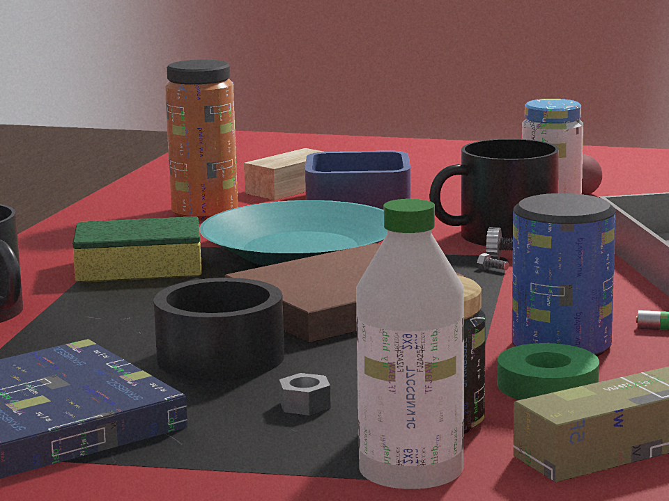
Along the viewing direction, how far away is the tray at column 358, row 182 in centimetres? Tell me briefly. Roughly 153.3 centimeters from the viewpoint.
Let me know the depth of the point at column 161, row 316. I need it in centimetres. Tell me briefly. Depth: 111.5 centimeters.
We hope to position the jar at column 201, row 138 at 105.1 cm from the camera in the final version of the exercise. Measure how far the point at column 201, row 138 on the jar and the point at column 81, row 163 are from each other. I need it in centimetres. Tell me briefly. Estimated: 432.9 centimeters.
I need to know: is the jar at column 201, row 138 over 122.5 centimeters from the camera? Yep
